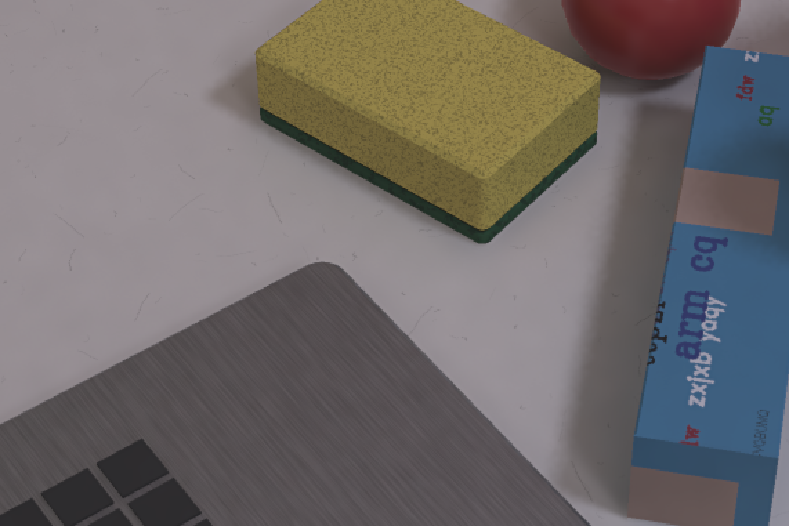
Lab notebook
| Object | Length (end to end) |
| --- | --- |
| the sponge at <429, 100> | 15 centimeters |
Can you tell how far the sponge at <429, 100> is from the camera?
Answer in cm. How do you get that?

Actual size ≈ 15.0 cm (given)
Edge pixels: (295, 20), (563, 172)
Apparent size = √((563 − 295)² + (172 − 20)²) = 308 px
Focal length ≈ 2210 px
Depth = focal length × actual size ÷ apparent size = 2210 × 15.0 ÷ 308 = 107.6 cm
